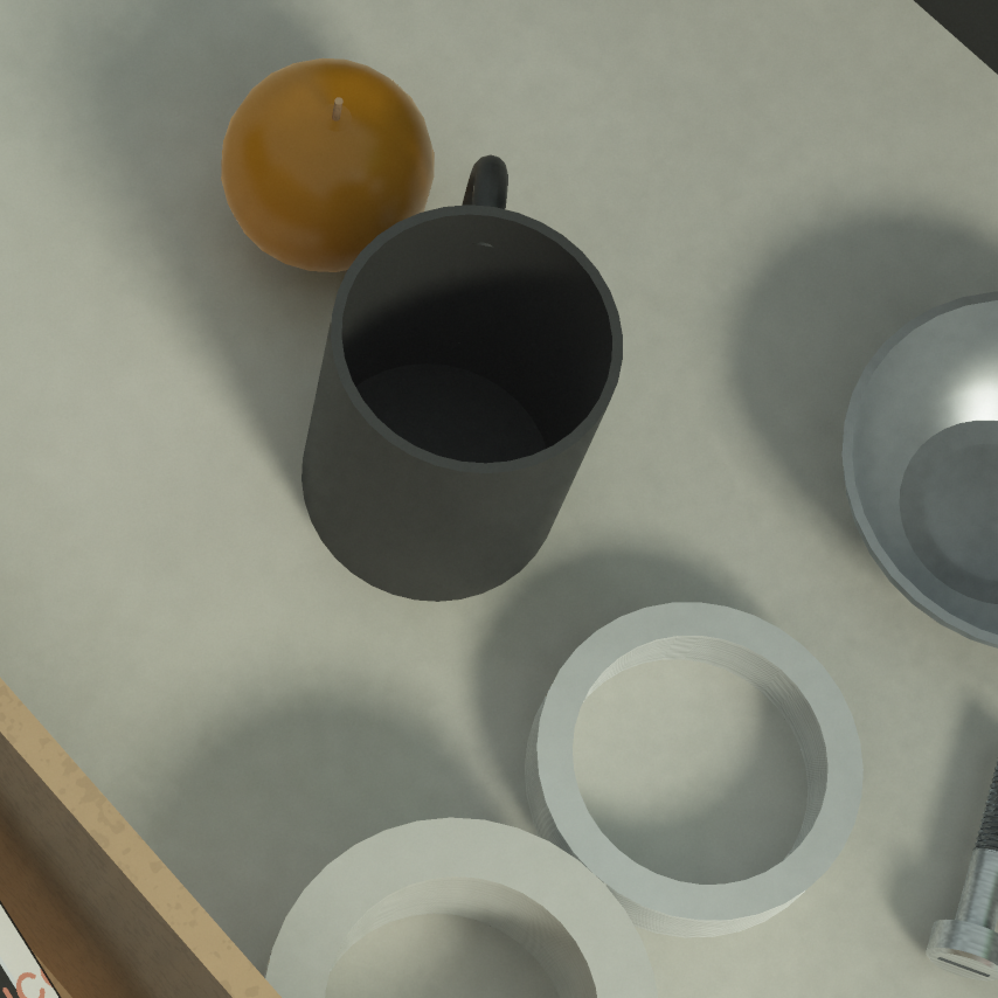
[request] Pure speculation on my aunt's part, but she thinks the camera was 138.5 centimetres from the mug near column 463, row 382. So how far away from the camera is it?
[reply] 85.9 centimetres
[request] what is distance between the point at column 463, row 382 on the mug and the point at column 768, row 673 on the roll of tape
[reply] 13.3 centimetres
